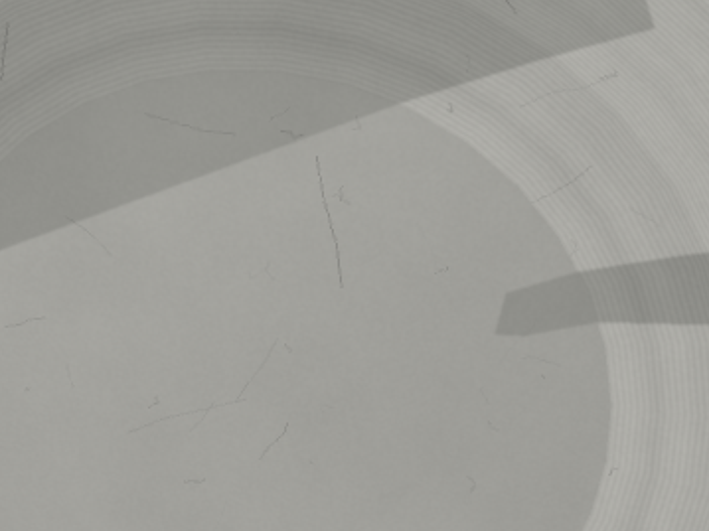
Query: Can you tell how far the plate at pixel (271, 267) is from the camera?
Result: The camera sees the plate at pixel (271, 267) at a depth of 15.3 cm.
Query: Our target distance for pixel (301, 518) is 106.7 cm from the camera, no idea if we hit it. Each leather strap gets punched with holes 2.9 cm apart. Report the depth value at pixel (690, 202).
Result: The depth of pixel (690, 202) is 13.8 cm.
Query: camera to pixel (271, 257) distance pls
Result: The range from the camera to pixel (271, 257) is 15.2 cm.
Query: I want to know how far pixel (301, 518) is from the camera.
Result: Pixel (301, 518) is at a depth of 16.8 cm.
